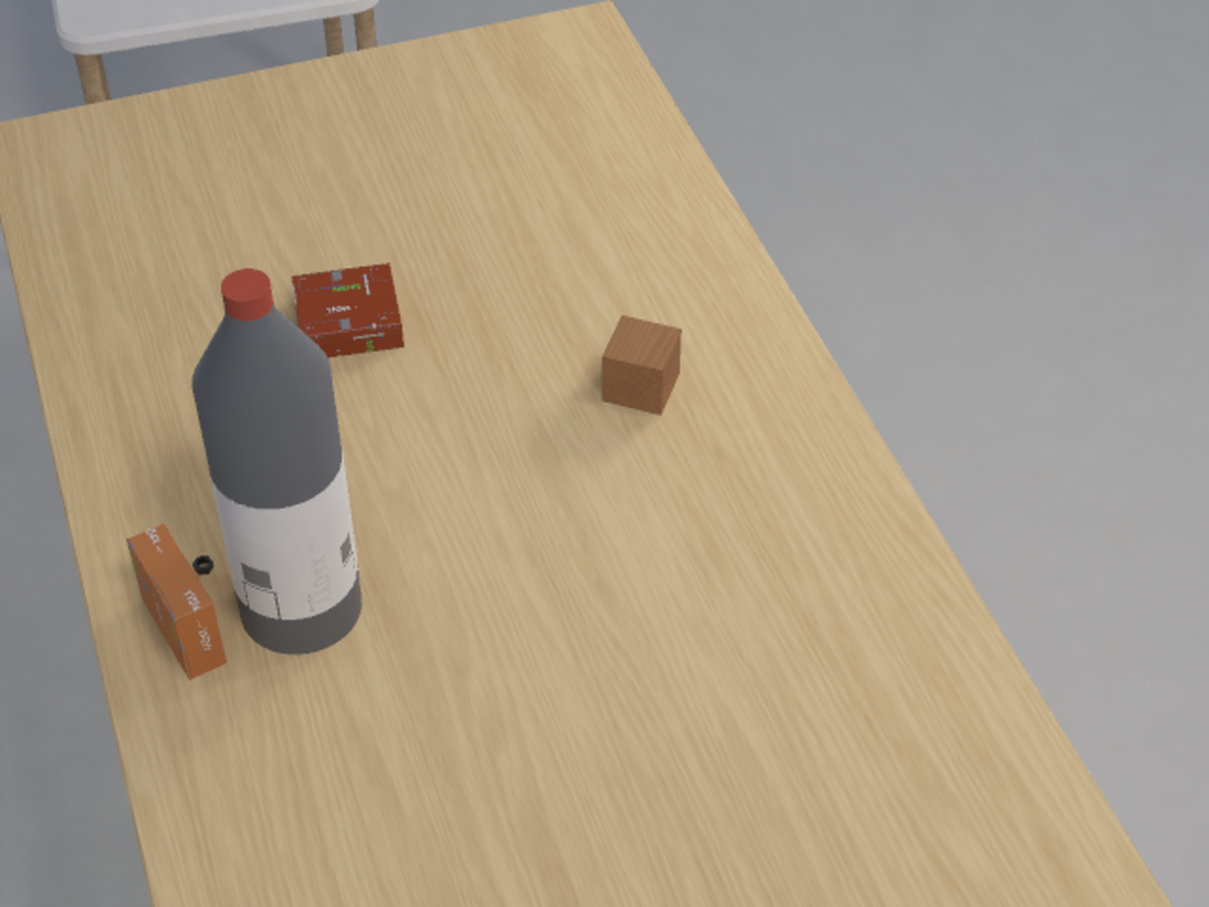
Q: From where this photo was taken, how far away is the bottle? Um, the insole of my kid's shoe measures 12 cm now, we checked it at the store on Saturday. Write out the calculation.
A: True size ≈ 8.6 cm
Edge pixels: (210, 474), (341, 447)
Apparent size = √((341 - 210)² + (474 - 447)²) = 134 px
Focal length ≈ 1970 px
Depth = focal length · true size / apparent size = 1970 · 8.6 / 134 = 126.4 cm
